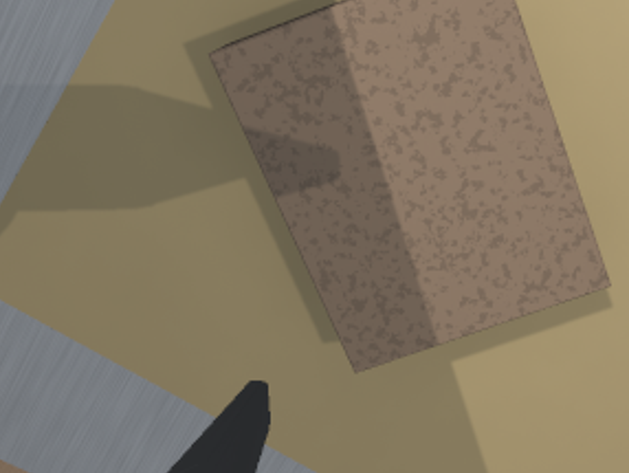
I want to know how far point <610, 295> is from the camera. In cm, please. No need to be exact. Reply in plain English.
28 cm or so.
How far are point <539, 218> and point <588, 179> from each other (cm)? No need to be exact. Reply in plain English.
Approximately 3 cm.
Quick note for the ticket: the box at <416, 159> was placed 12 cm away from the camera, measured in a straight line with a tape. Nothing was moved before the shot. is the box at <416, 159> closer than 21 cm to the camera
Yep
